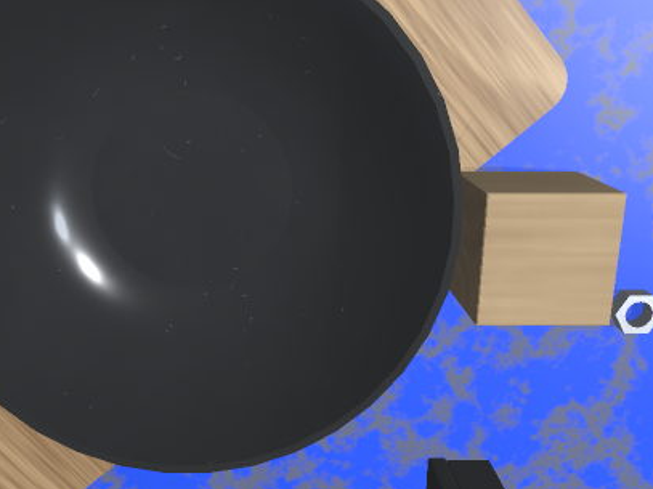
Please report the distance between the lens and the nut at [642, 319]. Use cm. 35.4 cm
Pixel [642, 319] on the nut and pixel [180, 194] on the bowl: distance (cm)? 19.1 cm
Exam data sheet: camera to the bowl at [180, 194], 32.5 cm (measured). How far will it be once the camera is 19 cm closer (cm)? 13.5 cm
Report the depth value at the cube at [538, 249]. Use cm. 29.7 cm
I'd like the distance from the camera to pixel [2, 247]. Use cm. 30.4 cm
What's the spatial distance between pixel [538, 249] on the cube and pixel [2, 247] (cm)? 19 cm
